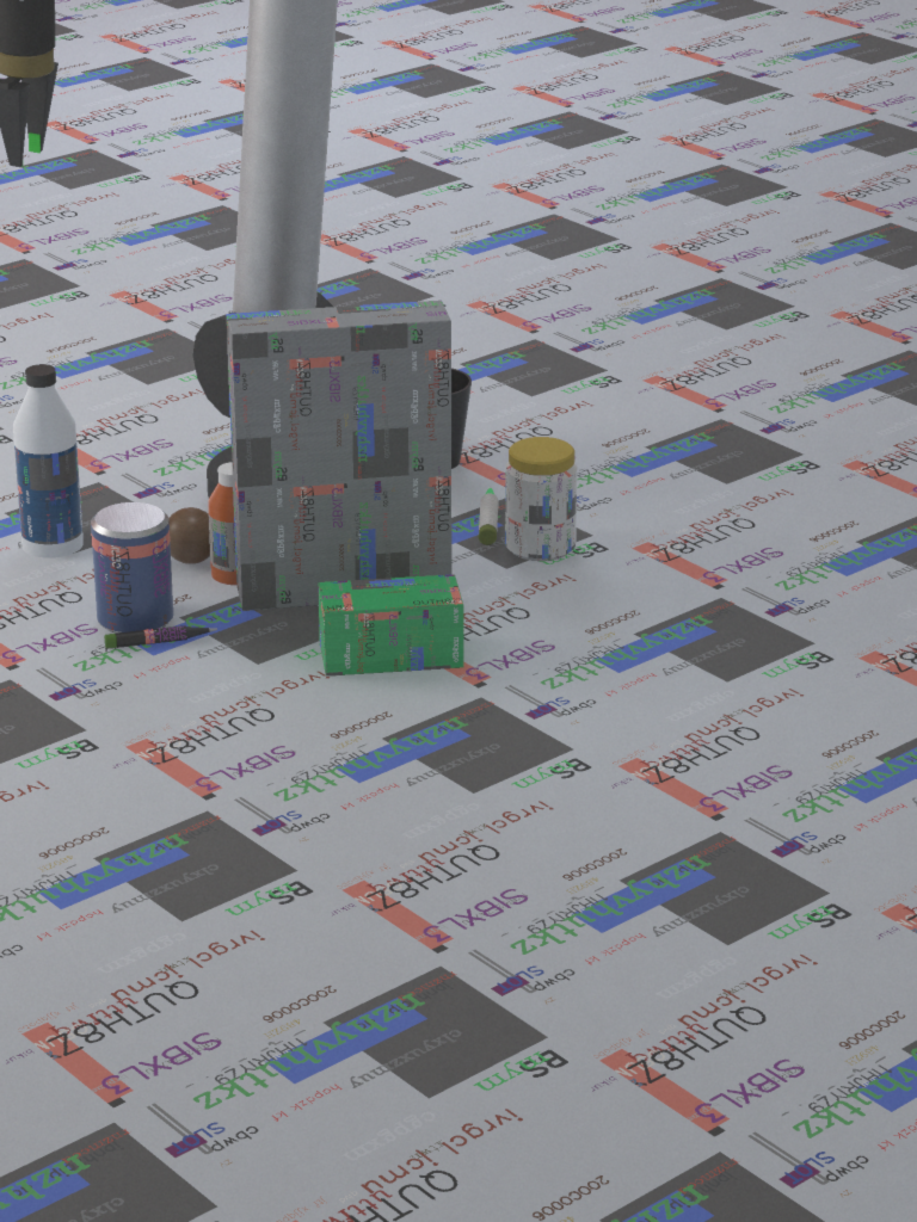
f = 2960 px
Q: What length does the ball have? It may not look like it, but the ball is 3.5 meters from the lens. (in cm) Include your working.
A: Depth = 350.0 cm, as given
Opposite edges: (188, 507), (191, 563)
Apparent span = √((191 - 188)² + (563 - 507)²) = 56 px
Physical span = depth × apparent span / focal length = 350.0 × 56 / 2960 = 6.6 cm
